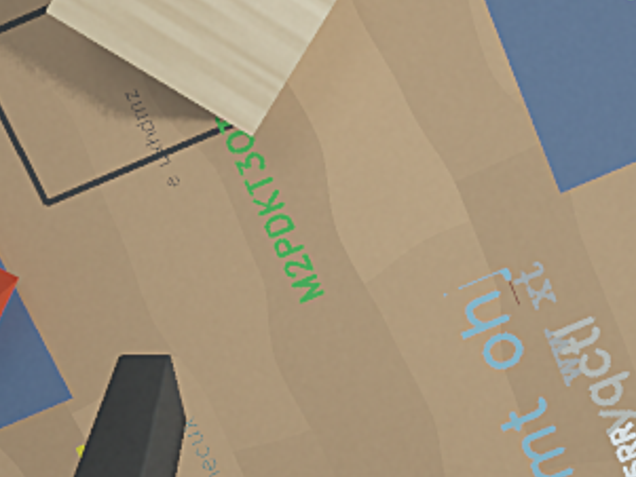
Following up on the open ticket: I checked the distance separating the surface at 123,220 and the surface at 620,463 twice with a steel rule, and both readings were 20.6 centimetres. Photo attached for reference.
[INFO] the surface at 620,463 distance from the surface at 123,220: 20.6 centimetres
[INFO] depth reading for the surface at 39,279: 30.3 centimetres
